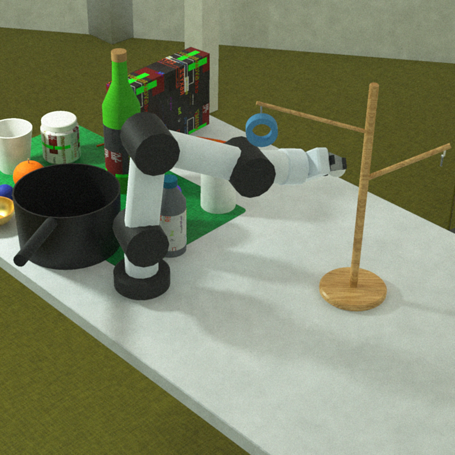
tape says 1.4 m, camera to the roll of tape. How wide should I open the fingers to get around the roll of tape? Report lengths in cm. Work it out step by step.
Depth = 140.0 cm, as given
Opposite edges: (245, 130), (277, 130)
Size in pixels = 277 - 245 = 32 px
Focal length ≈ 1010 px
Actual size = depth * size in pixels / focal length = 140.0 * 32 / 1010 = 4.4 cm
